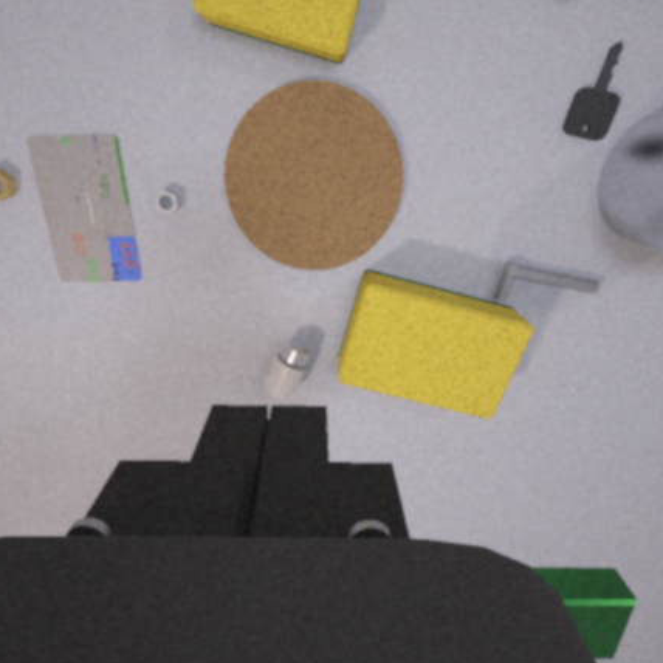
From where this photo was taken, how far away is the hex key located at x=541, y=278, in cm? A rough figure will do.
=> About 29 centimeters.
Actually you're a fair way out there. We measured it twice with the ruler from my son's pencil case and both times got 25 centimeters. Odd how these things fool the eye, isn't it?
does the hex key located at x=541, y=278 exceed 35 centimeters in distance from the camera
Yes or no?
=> No.
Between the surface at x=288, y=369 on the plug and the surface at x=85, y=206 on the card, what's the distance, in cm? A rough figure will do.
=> About 14 centimeters.
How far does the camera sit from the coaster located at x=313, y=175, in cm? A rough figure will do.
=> About 24 centimeters.
